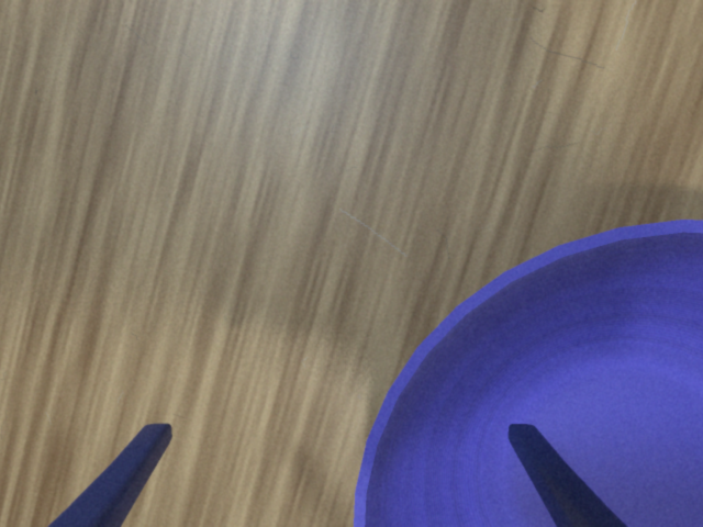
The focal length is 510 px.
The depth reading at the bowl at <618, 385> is 15.9 cm.
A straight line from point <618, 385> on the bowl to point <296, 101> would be 14 cm long.
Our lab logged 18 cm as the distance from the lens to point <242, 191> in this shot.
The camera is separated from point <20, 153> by 19.2 cm.
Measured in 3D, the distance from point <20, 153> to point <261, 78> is 9.8 cm.
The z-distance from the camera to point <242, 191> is 18 cm.
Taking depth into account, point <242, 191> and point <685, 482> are 17.5 cm apart.
